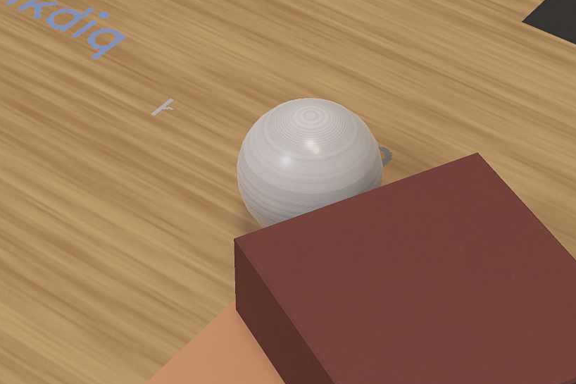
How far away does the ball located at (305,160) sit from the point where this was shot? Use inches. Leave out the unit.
16.1
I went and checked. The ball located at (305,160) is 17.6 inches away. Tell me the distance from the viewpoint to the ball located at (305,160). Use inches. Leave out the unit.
17.6
